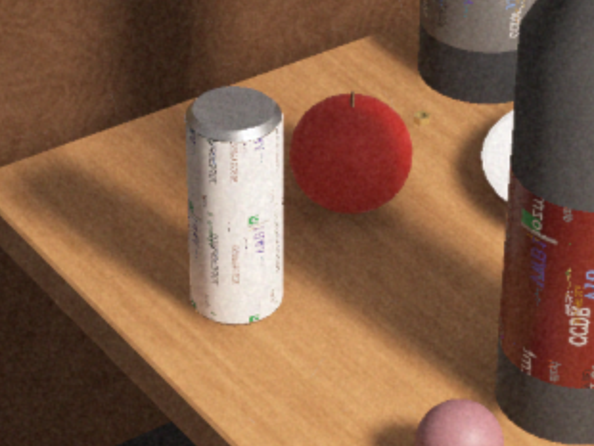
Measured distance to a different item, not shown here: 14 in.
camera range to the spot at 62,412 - 85 in
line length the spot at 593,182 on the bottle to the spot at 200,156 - 9 in
